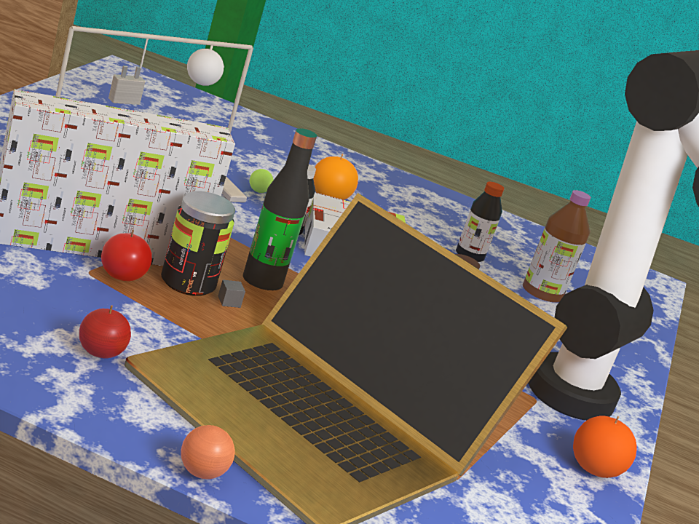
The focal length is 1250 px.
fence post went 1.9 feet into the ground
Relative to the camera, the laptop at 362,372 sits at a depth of 5.1 feet.
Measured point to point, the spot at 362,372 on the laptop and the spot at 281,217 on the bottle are 0.9 feet apart.
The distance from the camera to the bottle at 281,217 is 5.6 feet.
